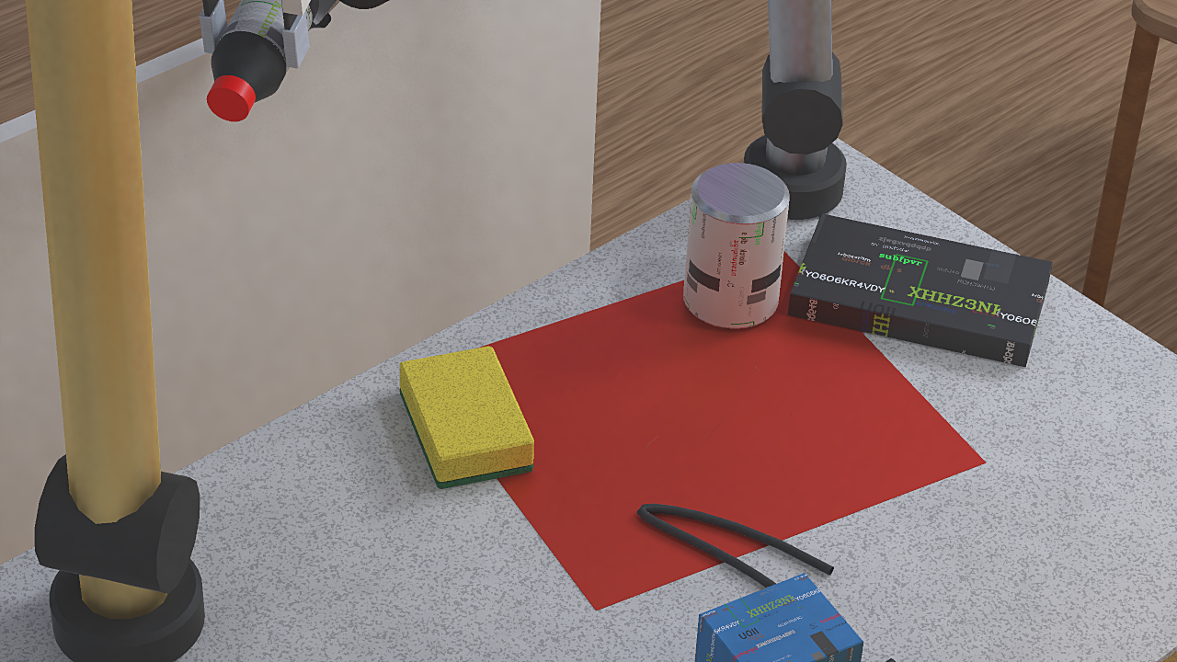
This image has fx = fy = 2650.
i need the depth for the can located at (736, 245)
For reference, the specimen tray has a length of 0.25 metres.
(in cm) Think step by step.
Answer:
Real size ≈ 12.7 cm
Edges: (726, 328), (743, 164)
Size in pixels = √((743 − 726)² + (328 − 164)²) = 165 px
Depth = focal length × real size ÷ size in pixels = 2650 × 12.7 ÷ 165 = 204.0 cm
